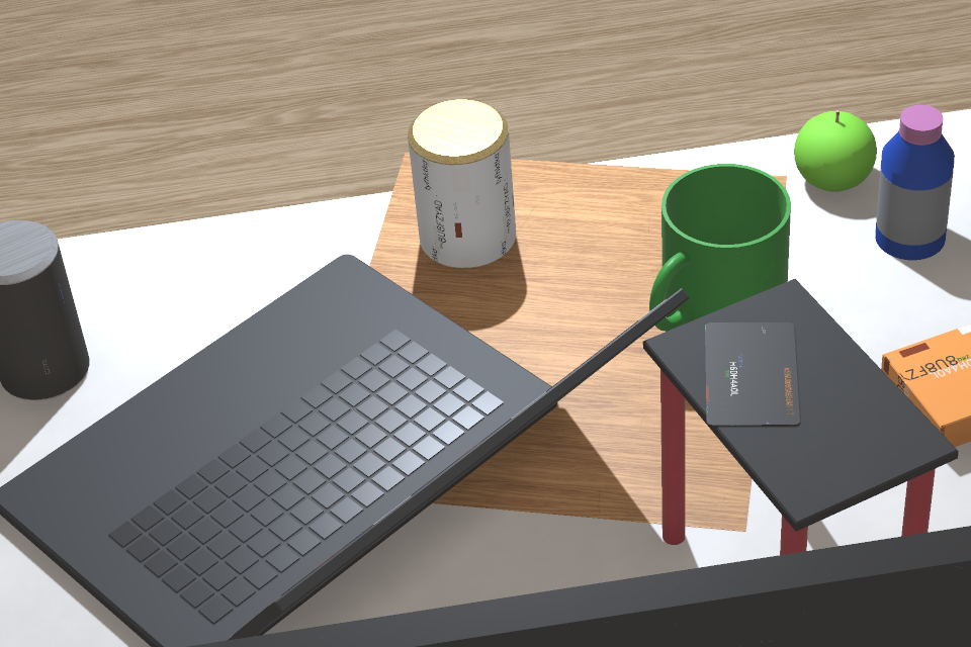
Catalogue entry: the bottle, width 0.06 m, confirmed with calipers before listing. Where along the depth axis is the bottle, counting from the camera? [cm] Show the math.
Actual span ≈ 6.0 cm (your figure)
Endpoints: (880, 178), (951, 186)
Span in the image = √((951 − 880)² + (186 − 178)²) = 71 px
Focal length ≈ 2140 px
Depth = focal length × actual span / span in the image = 2140 × 6.0 / 71 = 180.8 cm
